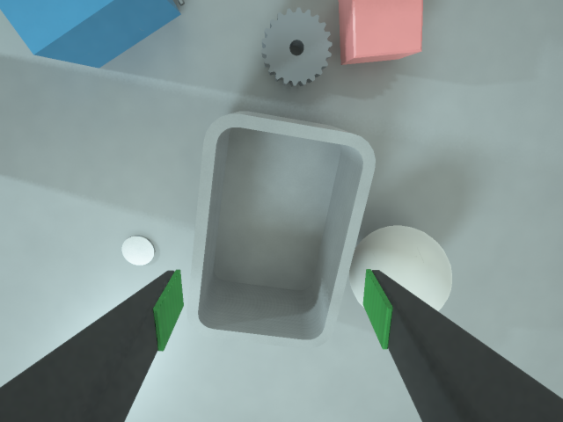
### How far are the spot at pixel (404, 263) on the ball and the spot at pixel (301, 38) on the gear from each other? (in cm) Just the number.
14.6

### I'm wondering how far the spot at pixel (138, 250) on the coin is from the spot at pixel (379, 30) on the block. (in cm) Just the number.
21.7

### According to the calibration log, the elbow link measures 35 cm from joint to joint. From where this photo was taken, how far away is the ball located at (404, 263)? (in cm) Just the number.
20.3

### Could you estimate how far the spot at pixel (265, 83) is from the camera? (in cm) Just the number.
22.4

